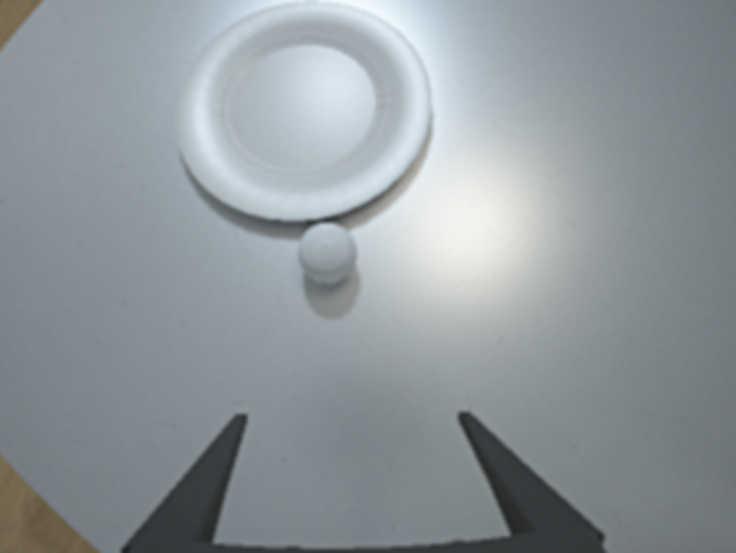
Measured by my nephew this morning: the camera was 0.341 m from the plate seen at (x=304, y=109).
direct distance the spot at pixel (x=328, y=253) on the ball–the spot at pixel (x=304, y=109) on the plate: 0.123 m.
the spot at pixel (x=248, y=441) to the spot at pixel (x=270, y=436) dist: 0.015 m.
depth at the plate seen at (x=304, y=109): 0.341 m.
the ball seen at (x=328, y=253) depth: 0.287 m.
